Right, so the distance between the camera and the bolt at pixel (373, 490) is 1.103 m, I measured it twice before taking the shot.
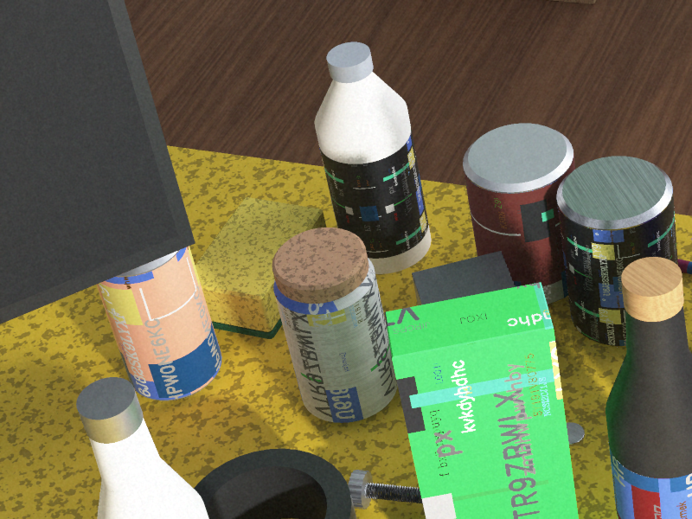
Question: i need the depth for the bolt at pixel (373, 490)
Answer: 1.103 m

